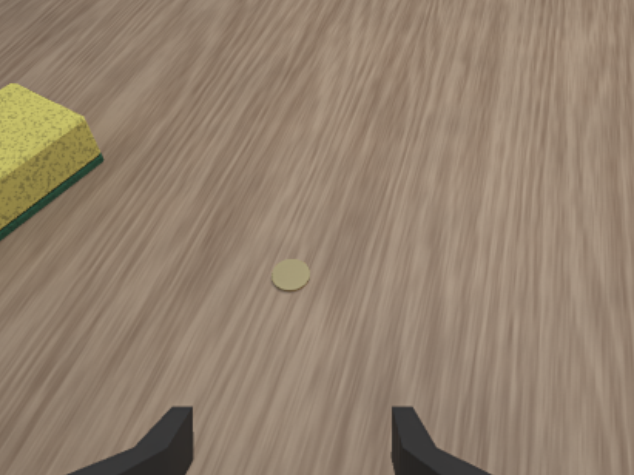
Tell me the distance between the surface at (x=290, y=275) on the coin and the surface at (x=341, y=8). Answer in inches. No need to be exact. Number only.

11

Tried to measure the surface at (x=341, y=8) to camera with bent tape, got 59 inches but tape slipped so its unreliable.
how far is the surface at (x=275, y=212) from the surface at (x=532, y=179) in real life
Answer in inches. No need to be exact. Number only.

6

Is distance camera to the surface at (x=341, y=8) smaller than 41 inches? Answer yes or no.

Yes.

